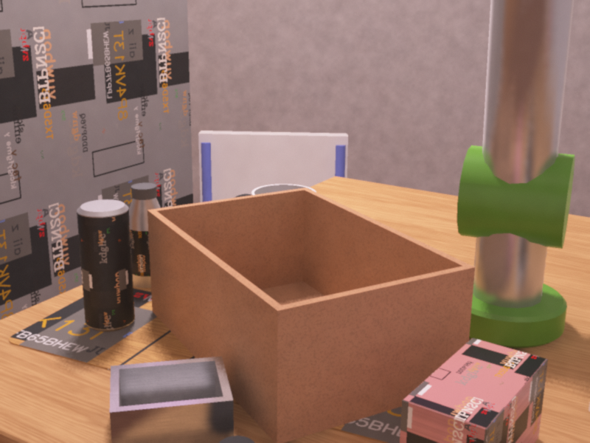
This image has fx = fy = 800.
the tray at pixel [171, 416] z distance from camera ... 633 mm
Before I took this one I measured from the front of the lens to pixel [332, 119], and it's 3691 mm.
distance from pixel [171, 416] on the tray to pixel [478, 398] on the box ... 239 mm
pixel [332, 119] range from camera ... 3691 mm
